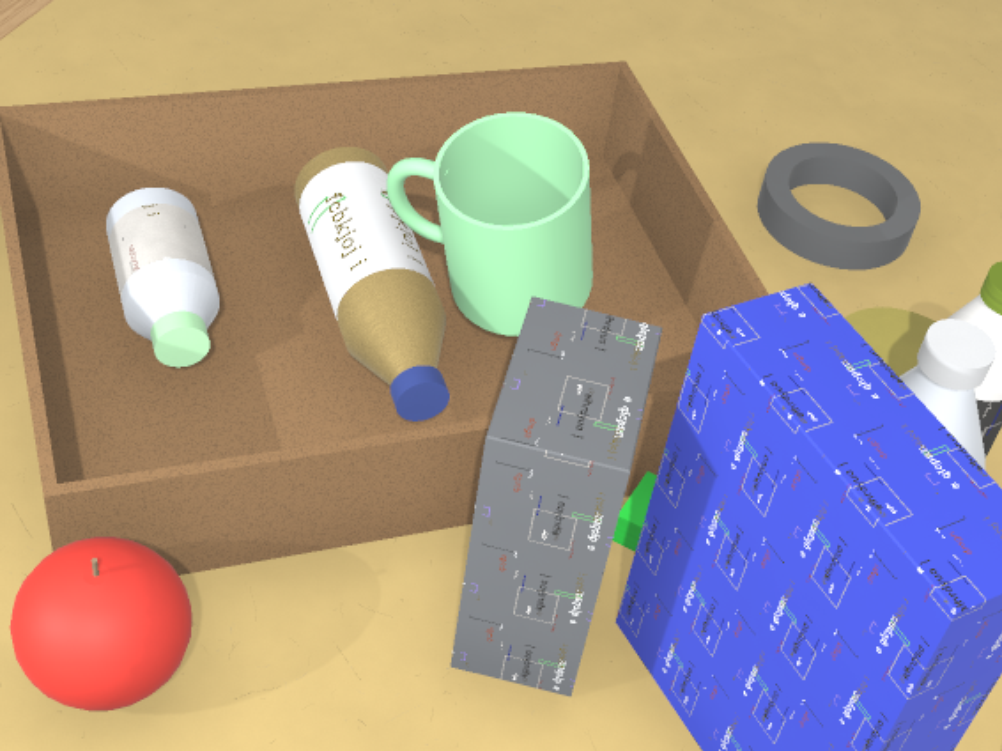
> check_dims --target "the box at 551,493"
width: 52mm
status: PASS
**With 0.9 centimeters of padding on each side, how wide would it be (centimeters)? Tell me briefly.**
It works out to 7 centimeters.

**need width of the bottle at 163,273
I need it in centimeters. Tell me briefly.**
The span of the bottle at 163,273 from edge to edge is 4.4 centimeters.

